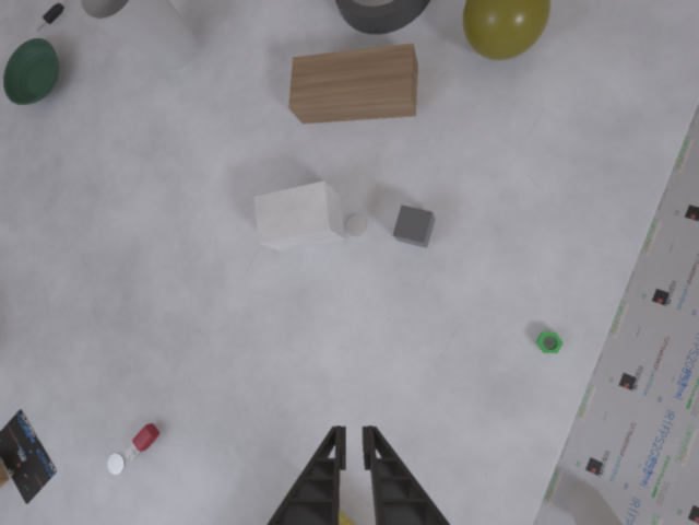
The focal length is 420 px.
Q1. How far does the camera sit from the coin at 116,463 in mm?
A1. That's 426 millimetres.

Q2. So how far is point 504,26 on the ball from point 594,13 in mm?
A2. ~101 millimetres

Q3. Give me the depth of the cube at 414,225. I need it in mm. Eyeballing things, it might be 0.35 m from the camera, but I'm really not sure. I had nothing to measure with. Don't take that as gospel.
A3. 345 millimetres, roughly.

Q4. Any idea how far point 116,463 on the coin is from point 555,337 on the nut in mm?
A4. About 431 millimetres, straight-line.

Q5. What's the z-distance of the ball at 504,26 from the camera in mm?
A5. About 317 millimetres from the camera.

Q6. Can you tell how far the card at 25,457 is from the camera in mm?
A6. I'd say 460 millimetres.

